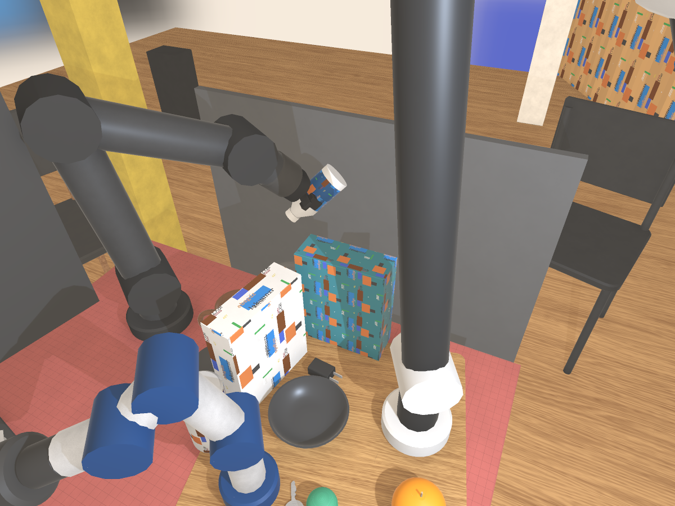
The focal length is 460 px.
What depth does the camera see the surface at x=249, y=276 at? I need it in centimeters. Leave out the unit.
101.1
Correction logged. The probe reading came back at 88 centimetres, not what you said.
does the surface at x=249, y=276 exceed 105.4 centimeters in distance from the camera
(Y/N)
N
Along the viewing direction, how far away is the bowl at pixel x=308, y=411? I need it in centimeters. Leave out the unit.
65.1
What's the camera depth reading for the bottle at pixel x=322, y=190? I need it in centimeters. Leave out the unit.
80.3
